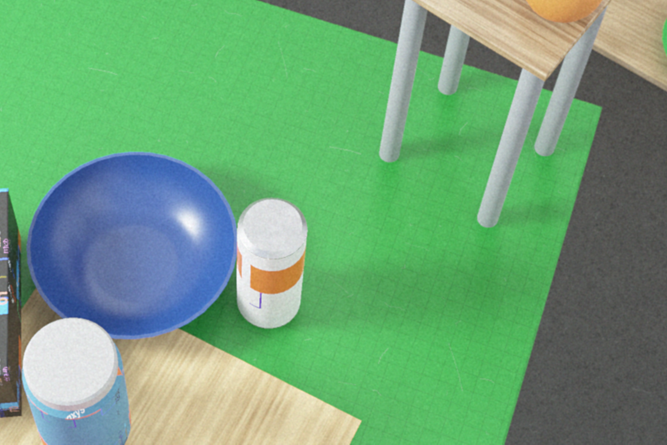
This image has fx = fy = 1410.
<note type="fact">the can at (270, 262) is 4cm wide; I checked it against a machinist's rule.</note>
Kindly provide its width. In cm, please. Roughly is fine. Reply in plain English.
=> I'll go with the given 4cm.
